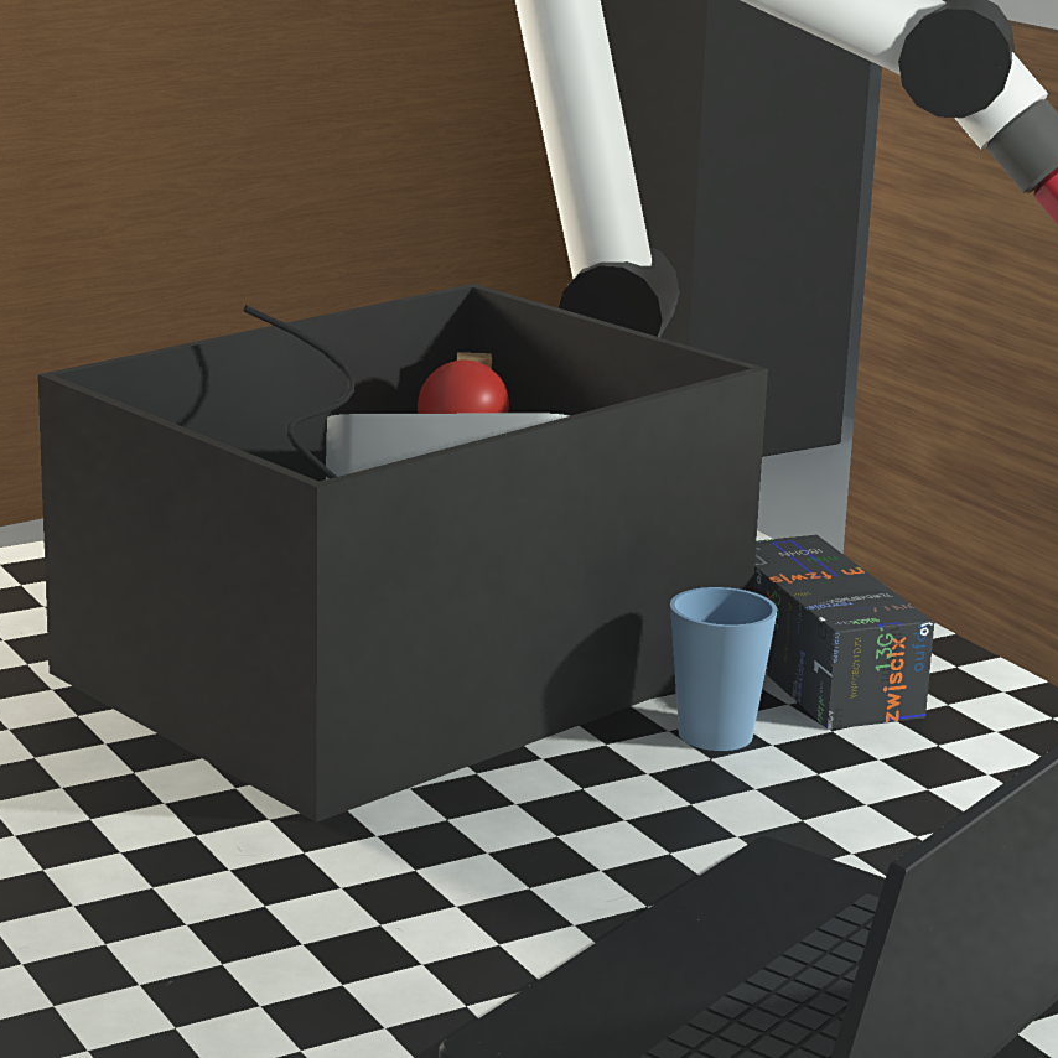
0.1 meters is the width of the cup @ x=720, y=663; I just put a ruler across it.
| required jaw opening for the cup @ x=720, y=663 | 0.1 meters |
